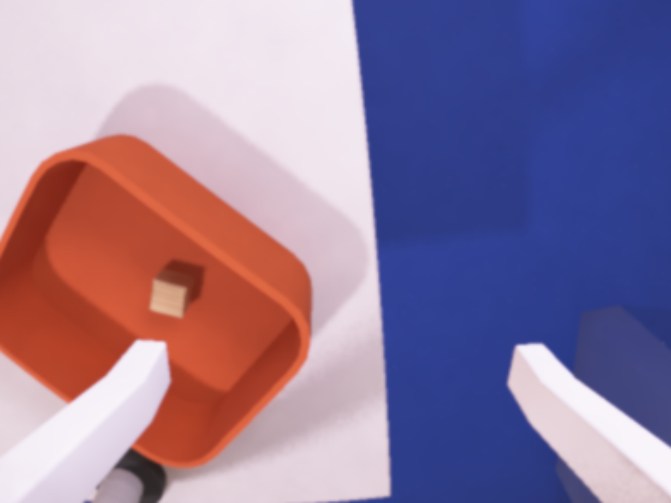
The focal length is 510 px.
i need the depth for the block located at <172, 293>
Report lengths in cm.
Roughly 39 centimeters.
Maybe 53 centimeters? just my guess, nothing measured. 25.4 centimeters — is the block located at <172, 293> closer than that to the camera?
No.
